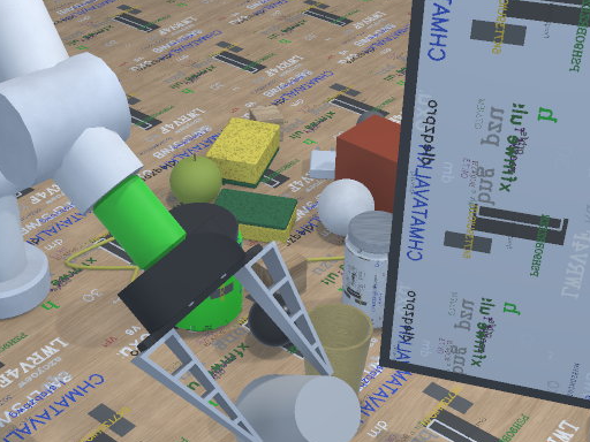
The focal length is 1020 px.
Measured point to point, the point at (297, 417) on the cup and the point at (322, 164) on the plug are 0.614 metres apart.
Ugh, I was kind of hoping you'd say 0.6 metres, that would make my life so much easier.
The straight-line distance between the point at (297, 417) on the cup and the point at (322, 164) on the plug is 0.614 metres.
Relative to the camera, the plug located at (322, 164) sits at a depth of 1.311 metres.
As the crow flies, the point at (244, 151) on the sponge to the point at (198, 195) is 0.102 metres.
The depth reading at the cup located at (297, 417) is 0.736 metres.
